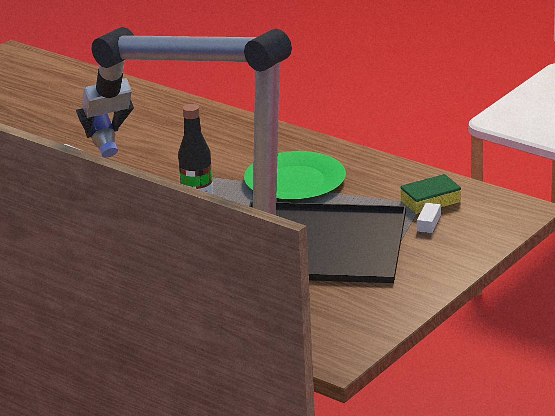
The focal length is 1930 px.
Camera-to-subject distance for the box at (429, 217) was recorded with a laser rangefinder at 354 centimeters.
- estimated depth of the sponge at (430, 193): 360 centimeters
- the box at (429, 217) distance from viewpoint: 354 centimeters
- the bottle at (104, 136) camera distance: 338 centimeters
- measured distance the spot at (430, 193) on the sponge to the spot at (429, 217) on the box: 8 centimeters
